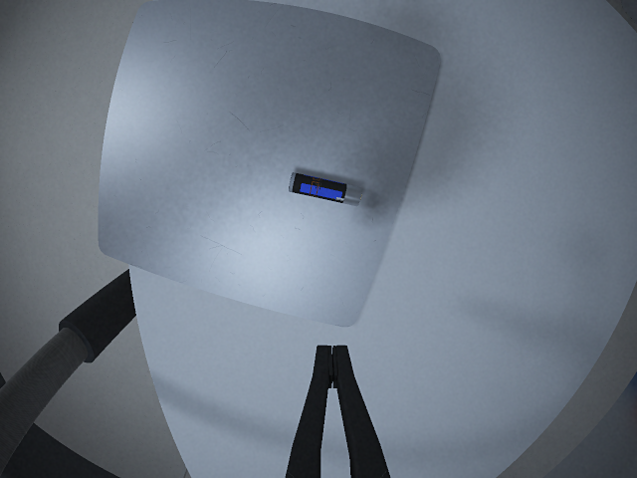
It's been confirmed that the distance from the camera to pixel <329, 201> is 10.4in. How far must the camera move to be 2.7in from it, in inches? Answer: 7.7
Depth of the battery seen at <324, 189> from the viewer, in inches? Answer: 9.6
